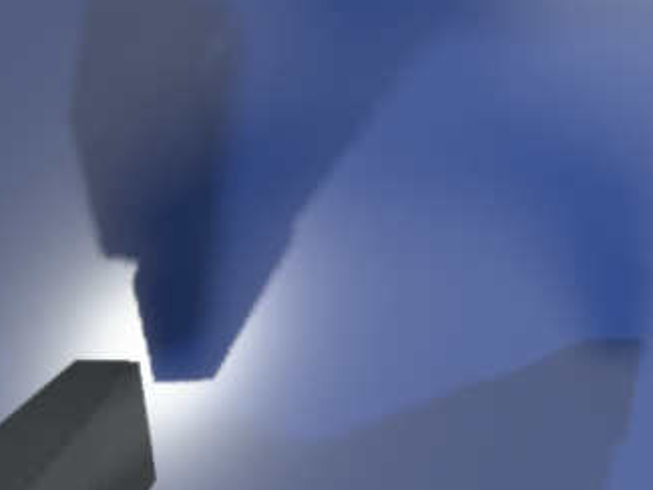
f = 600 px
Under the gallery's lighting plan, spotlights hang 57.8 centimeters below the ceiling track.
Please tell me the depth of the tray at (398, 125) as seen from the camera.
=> The depth of the tray at (398, 125) is 7.4 centimeters.
